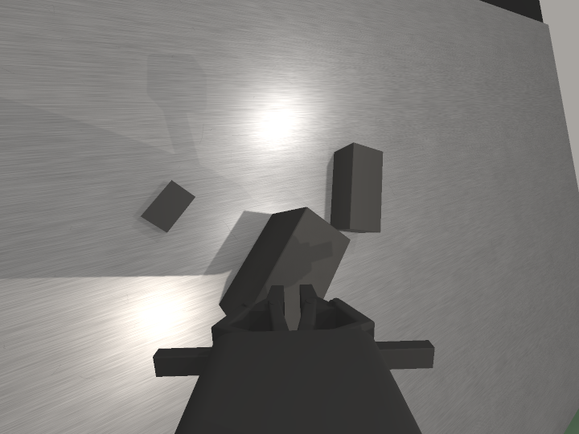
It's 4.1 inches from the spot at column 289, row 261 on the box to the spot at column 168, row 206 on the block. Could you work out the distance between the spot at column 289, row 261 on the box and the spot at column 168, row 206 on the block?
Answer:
4.1 inches.
